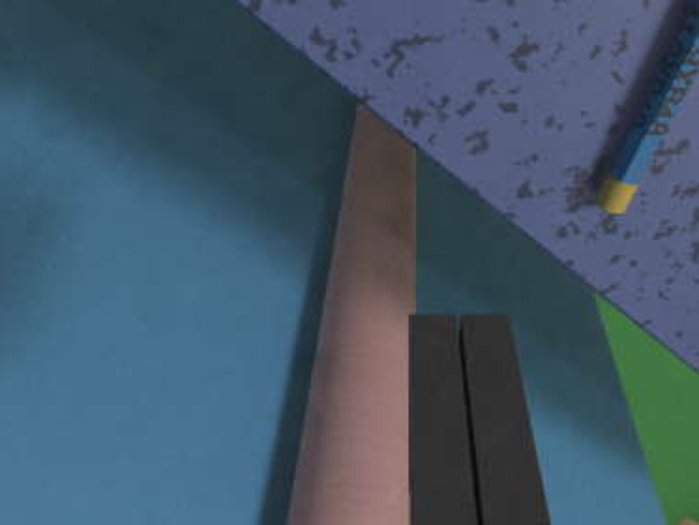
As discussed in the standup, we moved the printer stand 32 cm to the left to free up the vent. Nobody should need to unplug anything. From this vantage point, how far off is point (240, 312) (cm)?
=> 51.9 centimeters
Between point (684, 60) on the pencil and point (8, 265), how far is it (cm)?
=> 42.3 centimeters
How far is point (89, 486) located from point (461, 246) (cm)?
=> 62.9 centimeters
